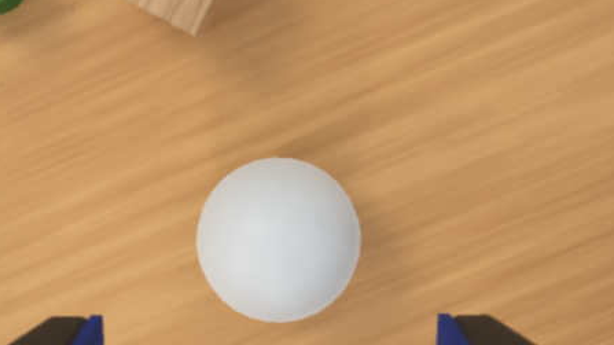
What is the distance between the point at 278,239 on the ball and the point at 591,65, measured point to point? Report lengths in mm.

138 millimetres

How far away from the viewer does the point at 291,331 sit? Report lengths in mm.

That's 290 millimetres.

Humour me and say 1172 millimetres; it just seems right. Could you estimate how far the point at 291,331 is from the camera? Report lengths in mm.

Looks like 290 millimetres.

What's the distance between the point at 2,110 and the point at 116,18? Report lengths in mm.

54 millimetres or so.

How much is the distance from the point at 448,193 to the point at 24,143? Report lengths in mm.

160 millimetres or so.

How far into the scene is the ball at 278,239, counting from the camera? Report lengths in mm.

It's 225 millimetres away.

